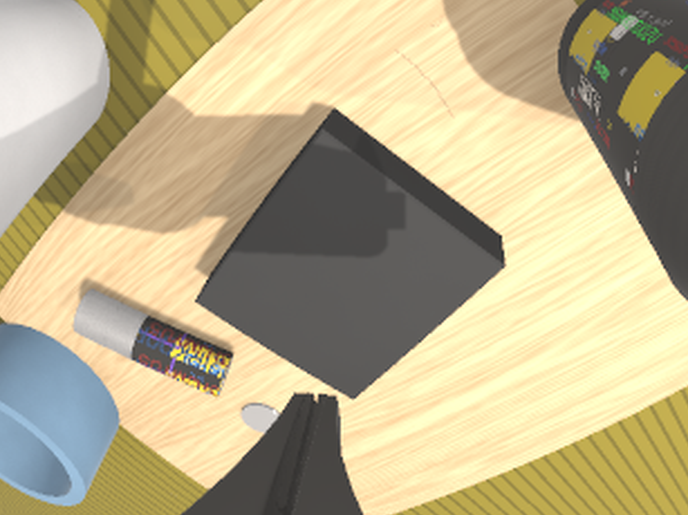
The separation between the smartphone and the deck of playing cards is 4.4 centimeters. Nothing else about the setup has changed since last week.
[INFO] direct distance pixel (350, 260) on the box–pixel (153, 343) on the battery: 10 centimeters
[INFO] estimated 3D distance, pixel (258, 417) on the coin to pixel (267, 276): 10.3 centimeters
